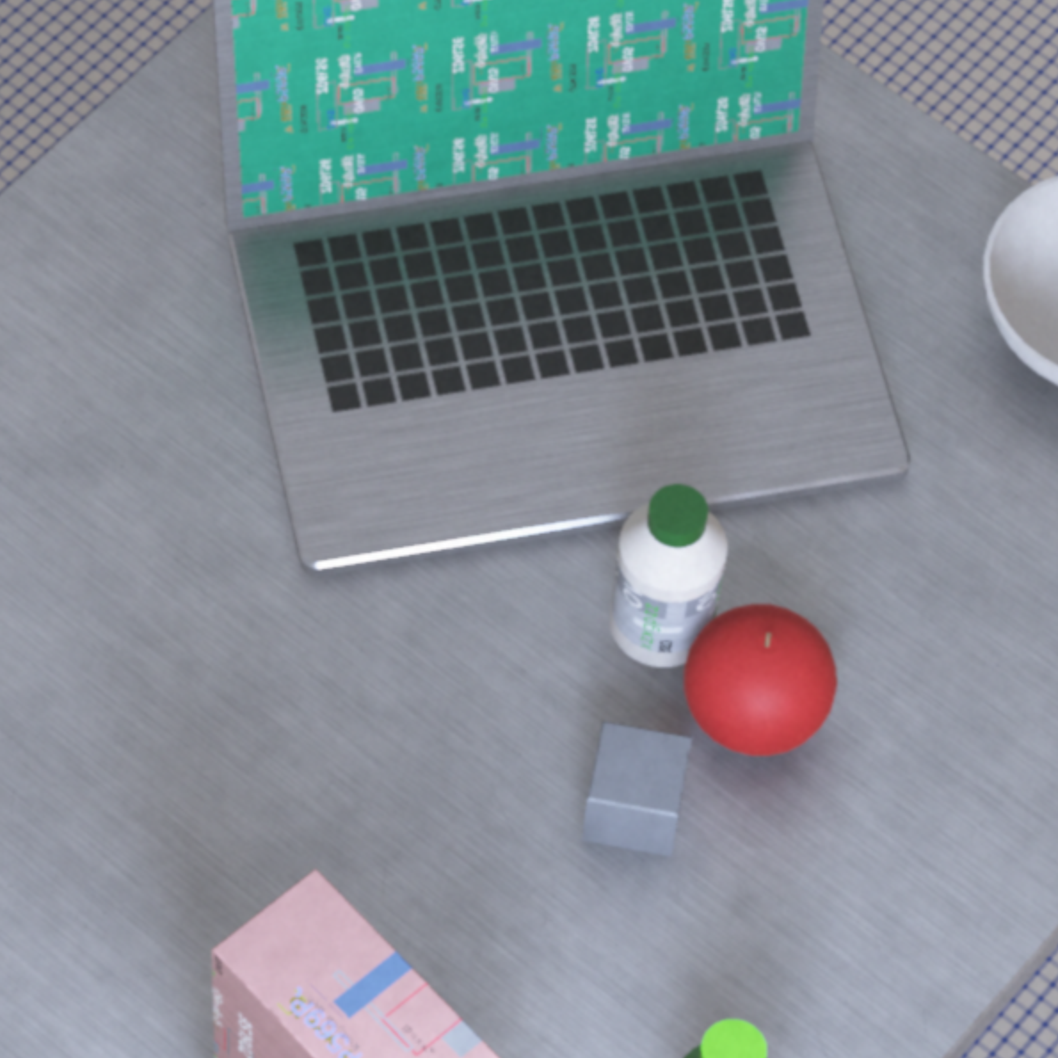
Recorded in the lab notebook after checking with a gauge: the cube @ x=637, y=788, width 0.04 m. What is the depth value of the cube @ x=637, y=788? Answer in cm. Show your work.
Actual span: about 4.0 cm (your figure)
Endpoints: (590, 780), (681, 796)
Span in pixels = sqrt((681 - 590)^2 + (796 - 780)^2) = 92 px
Focal length: about 4470 px
Distance = focal length * actual span / span in pixels = 4470 * 4.0 / 92 = 194.3 cm
